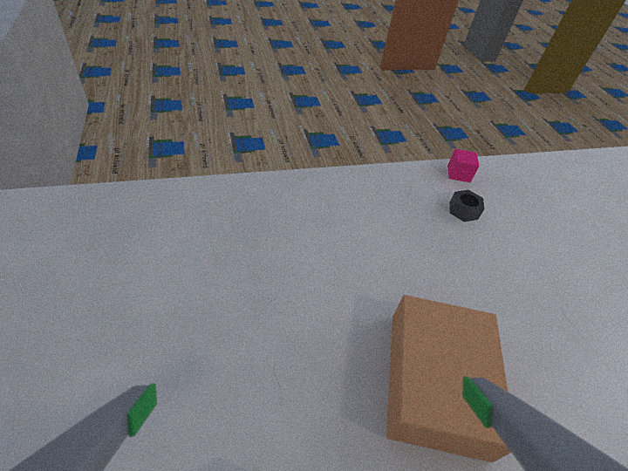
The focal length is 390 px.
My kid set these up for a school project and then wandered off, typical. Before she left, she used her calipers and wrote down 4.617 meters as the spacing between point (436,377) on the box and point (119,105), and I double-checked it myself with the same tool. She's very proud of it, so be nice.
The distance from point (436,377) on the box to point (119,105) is 4.617 meters.
